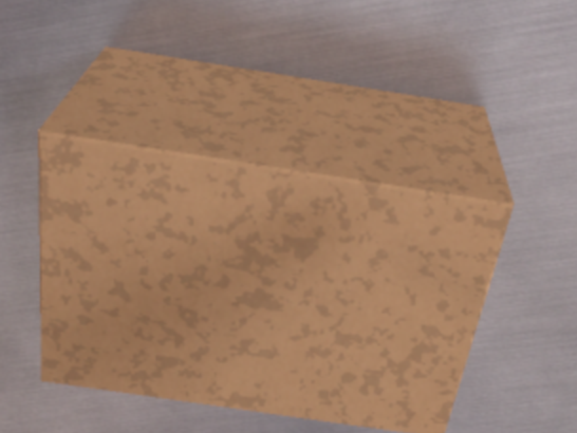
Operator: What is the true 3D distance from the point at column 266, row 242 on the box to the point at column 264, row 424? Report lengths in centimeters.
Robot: 14.5 centimetres
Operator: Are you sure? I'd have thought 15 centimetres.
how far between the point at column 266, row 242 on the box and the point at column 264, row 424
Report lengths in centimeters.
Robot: 14.5 centimetres
